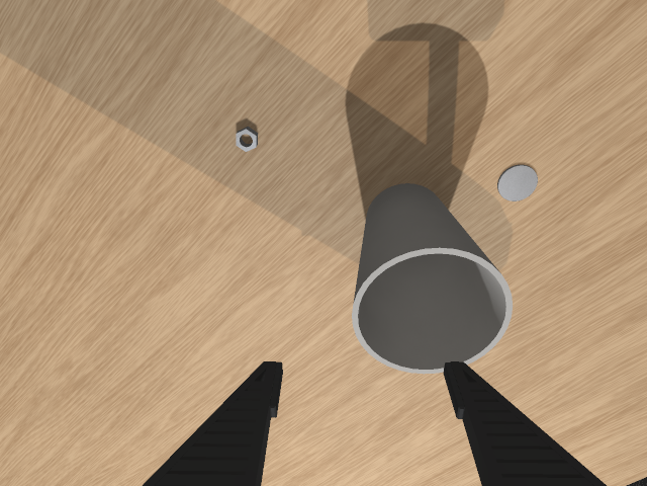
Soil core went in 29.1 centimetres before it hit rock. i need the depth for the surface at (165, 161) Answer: 29.3 centimetres.
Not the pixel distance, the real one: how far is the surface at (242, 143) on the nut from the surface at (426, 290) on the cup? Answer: 15 centimetres.
